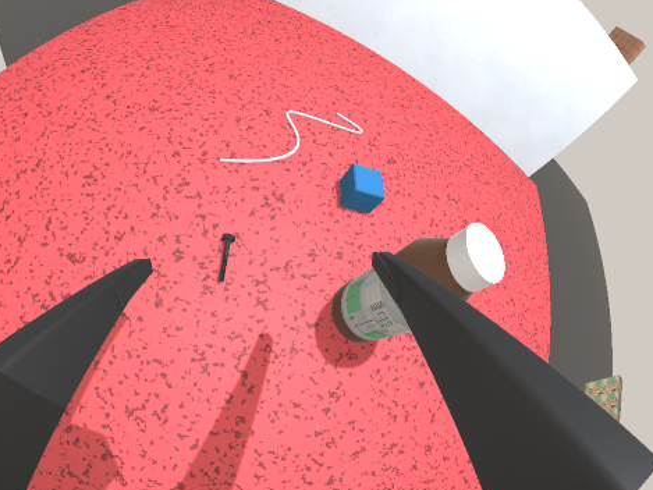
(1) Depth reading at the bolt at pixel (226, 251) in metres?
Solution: 0.19m
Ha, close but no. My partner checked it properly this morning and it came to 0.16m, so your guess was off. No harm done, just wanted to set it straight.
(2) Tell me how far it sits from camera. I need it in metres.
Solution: 0.16m
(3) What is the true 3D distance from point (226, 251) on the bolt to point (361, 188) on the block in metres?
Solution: 0.097m
